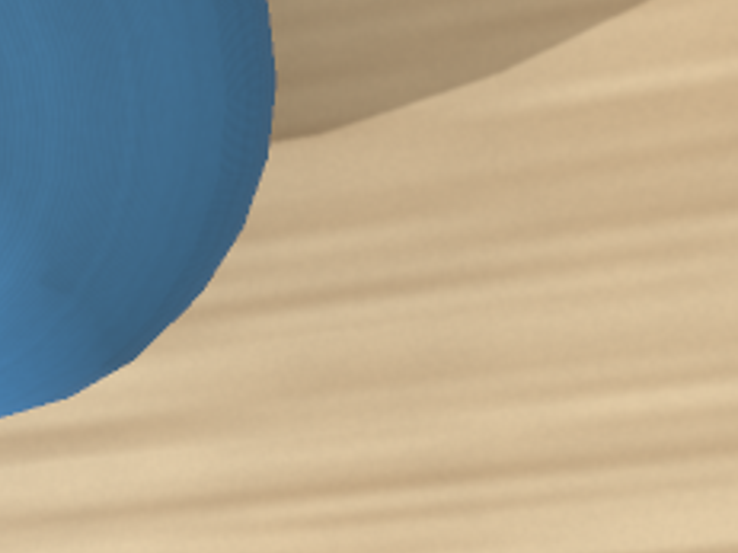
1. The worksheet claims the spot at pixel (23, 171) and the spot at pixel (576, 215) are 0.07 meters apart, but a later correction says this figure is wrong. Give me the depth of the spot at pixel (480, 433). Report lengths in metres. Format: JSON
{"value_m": 0.153}
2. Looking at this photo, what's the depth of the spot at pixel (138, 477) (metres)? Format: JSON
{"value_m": 0.158}
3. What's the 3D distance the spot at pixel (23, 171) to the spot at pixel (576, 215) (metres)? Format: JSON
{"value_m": 0.065}
